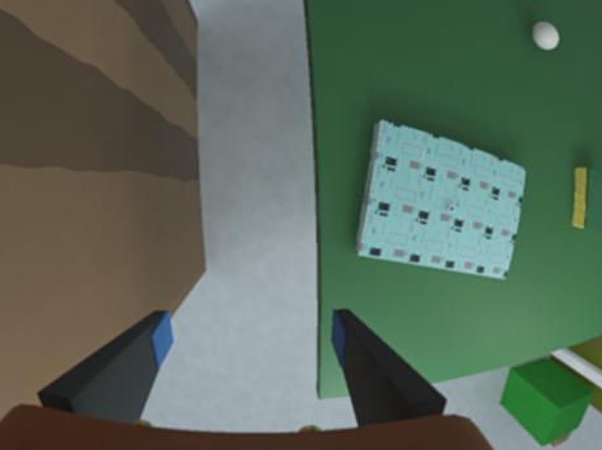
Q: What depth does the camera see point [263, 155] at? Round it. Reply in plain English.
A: Its depth is about 126 cm.
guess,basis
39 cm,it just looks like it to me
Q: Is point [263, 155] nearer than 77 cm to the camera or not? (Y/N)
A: N
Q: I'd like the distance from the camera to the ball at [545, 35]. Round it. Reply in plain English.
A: It's 37 cm away.
